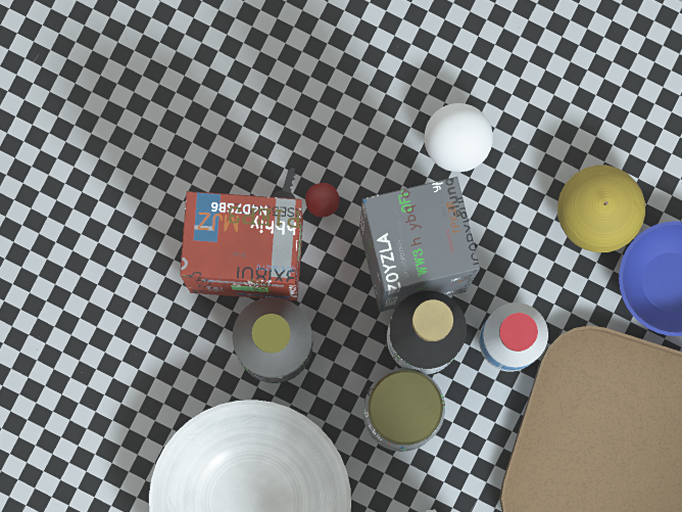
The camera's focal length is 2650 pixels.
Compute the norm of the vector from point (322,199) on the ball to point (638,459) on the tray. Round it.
Roughly 0.3 meters.

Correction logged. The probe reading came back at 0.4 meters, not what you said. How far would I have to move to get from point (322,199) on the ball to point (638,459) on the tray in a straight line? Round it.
0.4 meters.

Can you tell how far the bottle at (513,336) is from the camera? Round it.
Roughly 2.5 meters.

